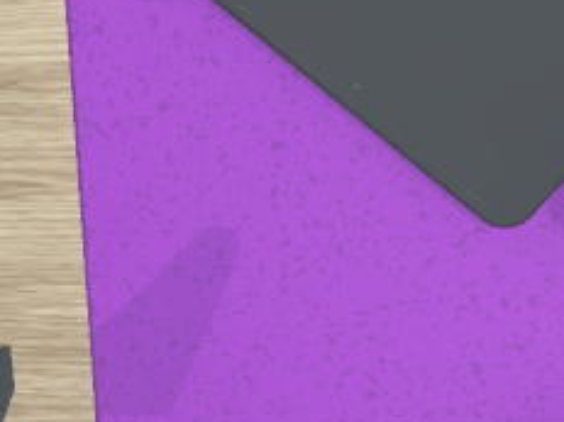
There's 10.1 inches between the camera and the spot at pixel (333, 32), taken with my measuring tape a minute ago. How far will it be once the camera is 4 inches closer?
6.1 inches.

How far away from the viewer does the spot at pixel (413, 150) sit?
10.3 inches.

